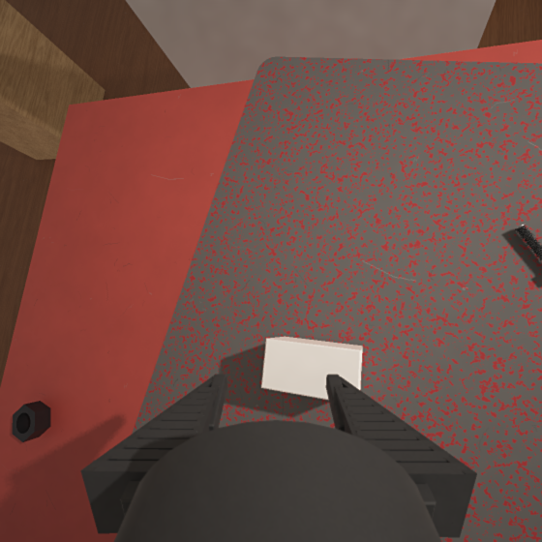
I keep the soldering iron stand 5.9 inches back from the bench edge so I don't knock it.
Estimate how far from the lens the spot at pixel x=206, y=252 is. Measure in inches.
11.9
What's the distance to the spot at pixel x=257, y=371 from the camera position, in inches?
10.5
